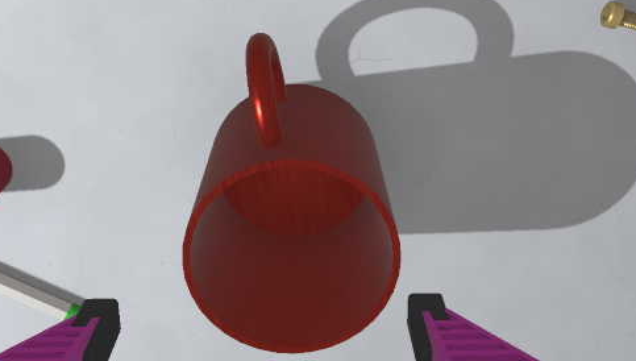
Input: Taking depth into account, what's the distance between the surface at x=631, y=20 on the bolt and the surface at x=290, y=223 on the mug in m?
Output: 0.191
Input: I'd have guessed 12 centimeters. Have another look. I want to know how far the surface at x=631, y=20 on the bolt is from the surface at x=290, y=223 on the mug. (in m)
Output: 0.191
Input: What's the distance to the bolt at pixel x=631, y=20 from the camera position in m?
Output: 0.354
